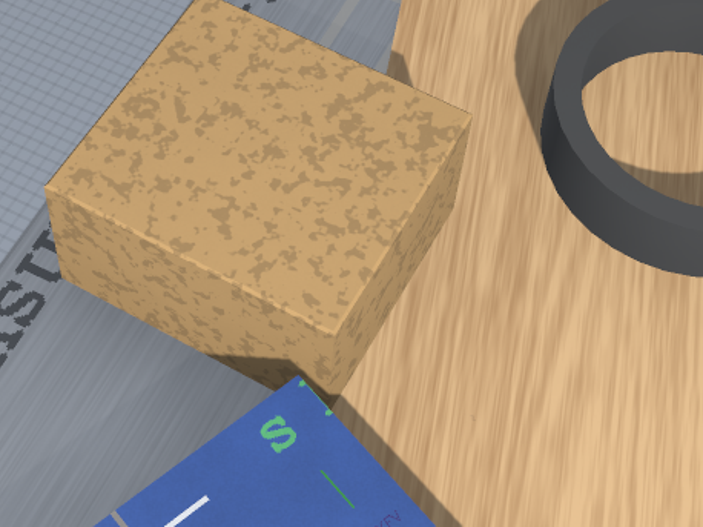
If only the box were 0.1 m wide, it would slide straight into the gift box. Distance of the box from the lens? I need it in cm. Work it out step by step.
Actual span ≈ 9.8 cm
Edges: (106, 110), (413, 274)
Span in pixels = √((413 - 106)² + (274 - 110)²) = 348 px
Focal length ≈ 1520 px
Depth = focal length × actual span / span in pixels = 1520 × 9.8 / 348 = 42.8 cm
